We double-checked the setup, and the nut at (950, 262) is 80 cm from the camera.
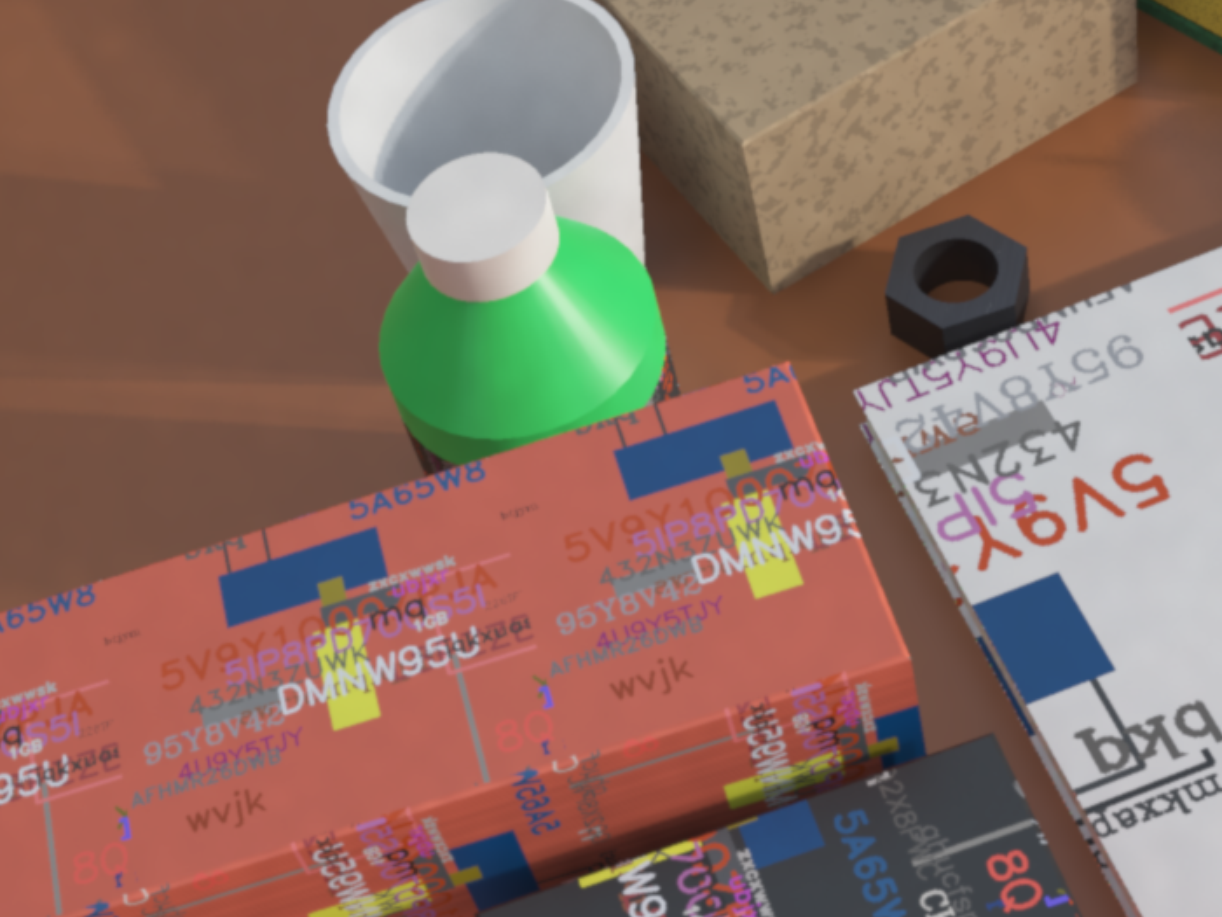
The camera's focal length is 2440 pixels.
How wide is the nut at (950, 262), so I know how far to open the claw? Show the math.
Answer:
Depth ≈ 80.0 cm (your figure)
Endpoints: (887, 307), (1026, 261)
Size in the image = √((1026 - 887)² + (307 - 261)²) = 146 px
Real size = depth · size in the image / focal length = 80.0 · 146 / 2440 = 4.8 cm
